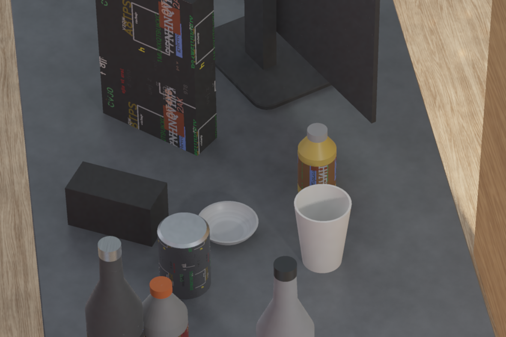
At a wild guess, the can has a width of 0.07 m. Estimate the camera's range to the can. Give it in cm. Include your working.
Actual span ≈ 7.3 cm
Endpoints: (158, 257), (210, 255)
Span in pixels = √((210 - 158)² + (257 - 255)²) = 52 px
Focal length ≈ 2320 px
Depth = focal length × actual span / span in pixels = 2320 × 7.3 / 52 = 325.7 cm
